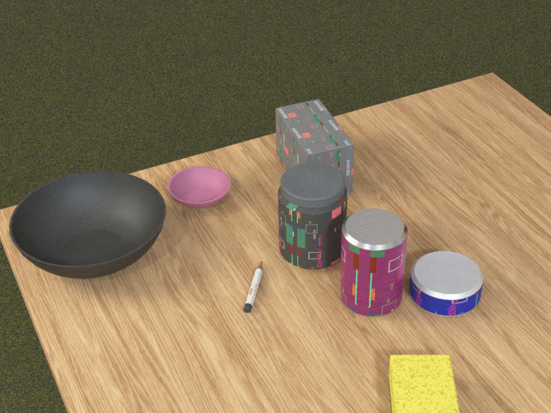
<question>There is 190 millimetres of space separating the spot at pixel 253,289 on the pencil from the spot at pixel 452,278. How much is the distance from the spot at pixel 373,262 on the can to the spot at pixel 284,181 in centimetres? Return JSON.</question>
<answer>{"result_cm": 12.8}</answer>
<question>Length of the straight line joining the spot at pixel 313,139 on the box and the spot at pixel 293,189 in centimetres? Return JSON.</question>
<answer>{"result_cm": 12.9}</answer>
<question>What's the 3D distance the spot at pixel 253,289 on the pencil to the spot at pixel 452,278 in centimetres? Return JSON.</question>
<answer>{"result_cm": 19}</answer>
